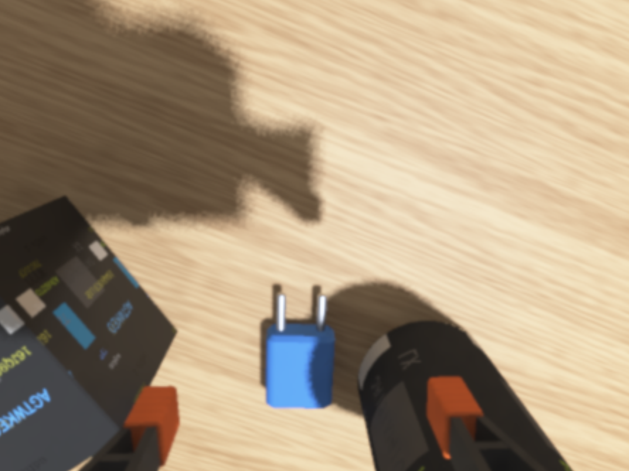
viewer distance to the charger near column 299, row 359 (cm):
24.2
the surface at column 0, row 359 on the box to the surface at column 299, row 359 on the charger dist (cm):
12.2
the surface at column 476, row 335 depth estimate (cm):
26.1
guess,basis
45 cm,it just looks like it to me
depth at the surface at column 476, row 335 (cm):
26.1
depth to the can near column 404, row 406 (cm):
19.8
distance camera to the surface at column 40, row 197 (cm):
23.6
